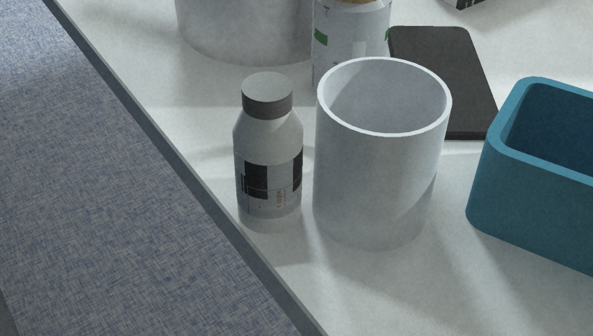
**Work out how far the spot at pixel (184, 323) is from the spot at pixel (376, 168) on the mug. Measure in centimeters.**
104.3 centimetres

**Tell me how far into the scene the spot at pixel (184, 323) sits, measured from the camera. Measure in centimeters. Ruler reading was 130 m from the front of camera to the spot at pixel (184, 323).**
Roughly 132.2 centimetres. The 130 m figure must have the wrong number or unit.

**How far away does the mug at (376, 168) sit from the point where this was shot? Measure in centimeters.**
36.8 centimetres

